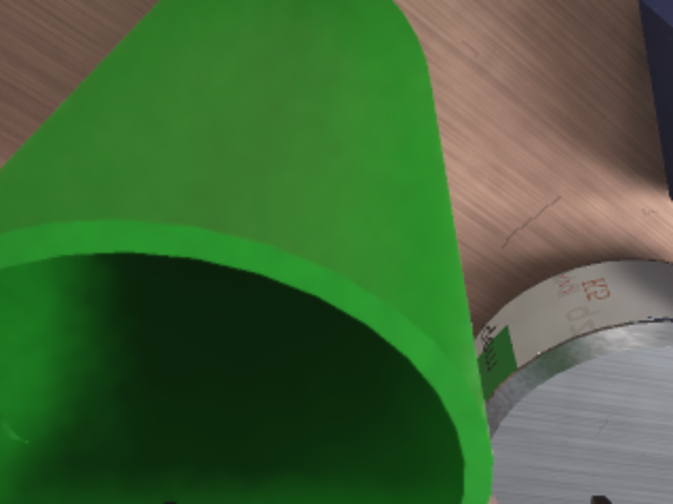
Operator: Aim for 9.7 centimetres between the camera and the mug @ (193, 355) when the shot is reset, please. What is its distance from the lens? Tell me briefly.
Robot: It's about 13.5 centimetres away.
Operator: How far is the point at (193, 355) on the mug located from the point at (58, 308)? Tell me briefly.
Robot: That's roughly 2.8 centimetres.
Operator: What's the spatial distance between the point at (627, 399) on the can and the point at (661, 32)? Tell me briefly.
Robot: 8.4 centimetres or so.
